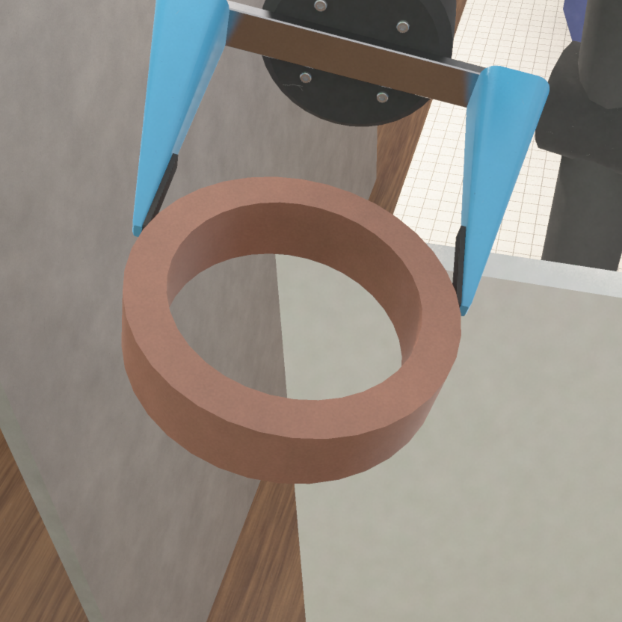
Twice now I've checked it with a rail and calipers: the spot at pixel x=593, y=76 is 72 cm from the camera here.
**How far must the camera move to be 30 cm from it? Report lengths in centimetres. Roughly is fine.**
42 cm

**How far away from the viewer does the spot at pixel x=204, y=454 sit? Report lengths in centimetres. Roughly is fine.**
About 33 cm

